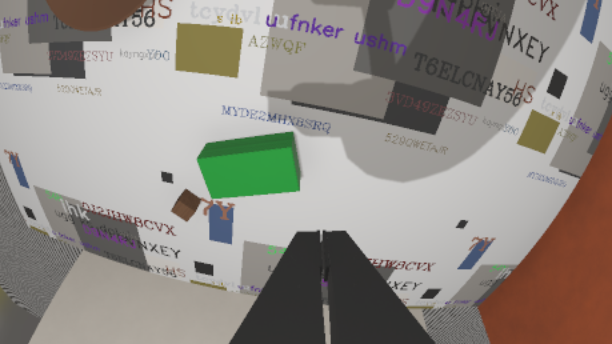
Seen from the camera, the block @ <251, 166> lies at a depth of 26.9 centimeters.
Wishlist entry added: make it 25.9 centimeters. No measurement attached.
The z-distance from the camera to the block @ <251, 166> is 26.9 centimeters.
